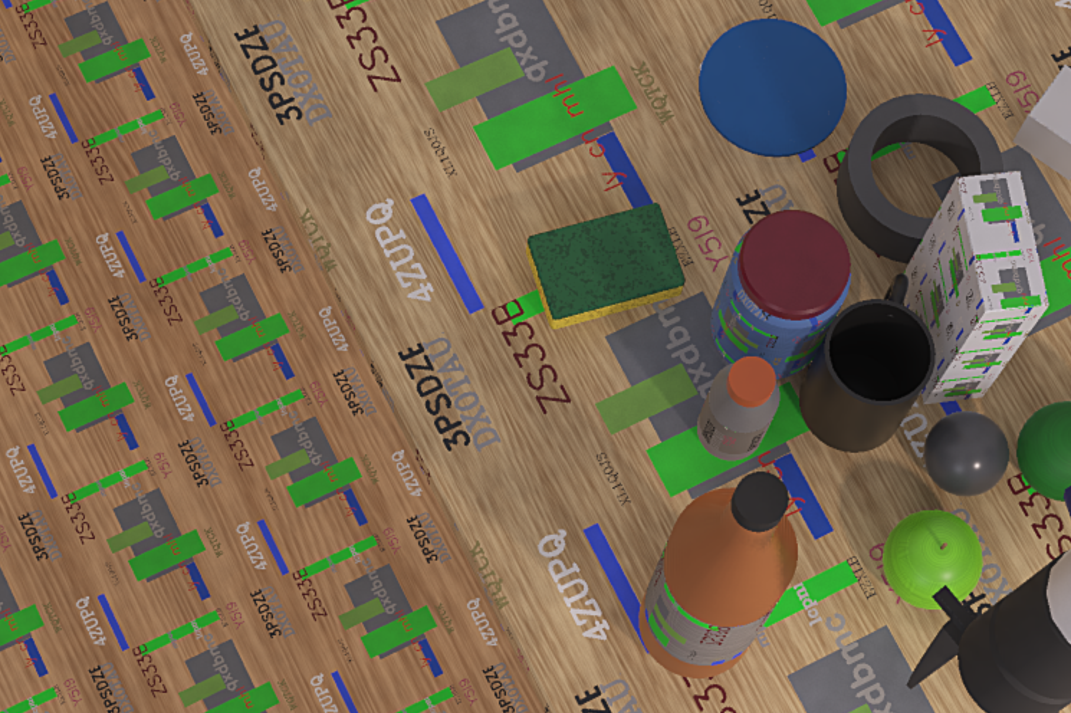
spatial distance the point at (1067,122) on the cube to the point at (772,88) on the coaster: 0.21 m
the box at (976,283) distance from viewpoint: 1.65 m
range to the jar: 1.69 m
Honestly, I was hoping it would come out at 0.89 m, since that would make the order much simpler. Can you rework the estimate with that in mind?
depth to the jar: 1.69 m
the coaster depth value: 1.88 m
